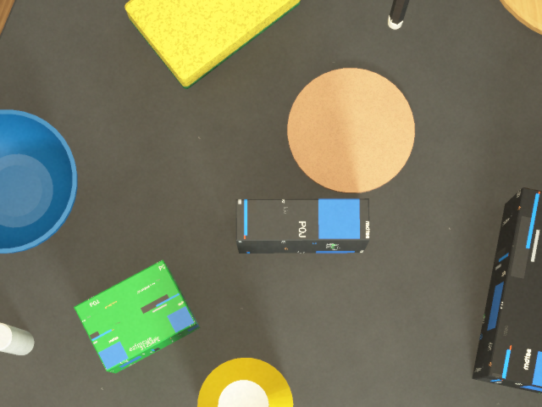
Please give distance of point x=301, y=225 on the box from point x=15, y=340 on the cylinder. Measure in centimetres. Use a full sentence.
The straight-line distance between point x=301, y=225 on the box and point x=15, y=340 on the cylinder is 20.2 centimetres.
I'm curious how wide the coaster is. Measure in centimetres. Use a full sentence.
The width across the coaster works out to 9.1 centimetres.
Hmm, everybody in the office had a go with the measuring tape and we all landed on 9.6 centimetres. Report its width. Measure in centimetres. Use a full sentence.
The width across the coaster works out to 9.6 centimetres.
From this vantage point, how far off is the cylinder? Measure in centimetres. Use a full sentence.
The cylinder sits 88.9 centimetres from the camera.
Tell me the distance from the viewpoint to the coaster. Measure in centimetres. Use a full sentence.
The depth of the coaster is 97.6 centimetres.
